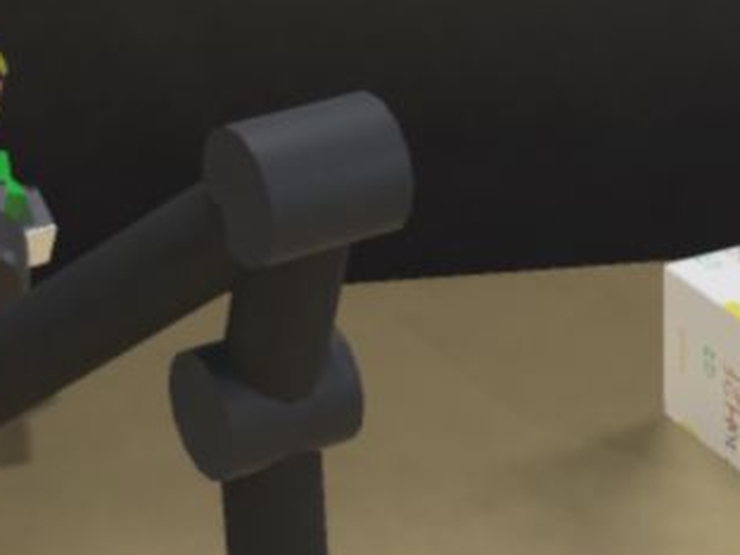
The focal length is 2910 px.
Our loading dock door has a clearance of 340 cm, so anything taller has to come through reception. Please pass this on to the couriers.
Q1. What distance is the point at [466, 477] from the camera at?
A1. 144.2 cm

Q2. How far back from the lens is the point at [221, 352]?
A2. 119.8 cm

